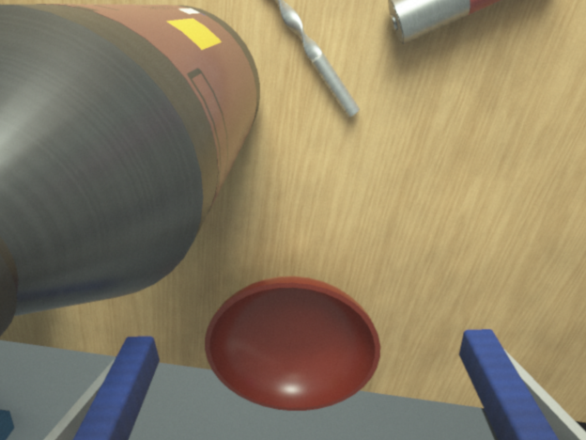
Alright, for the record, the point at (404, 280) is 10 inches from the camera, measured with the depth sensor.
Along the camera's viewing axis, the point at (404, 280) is 10 inches out.
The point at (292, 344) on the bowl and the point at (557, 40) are 9 inches apart.
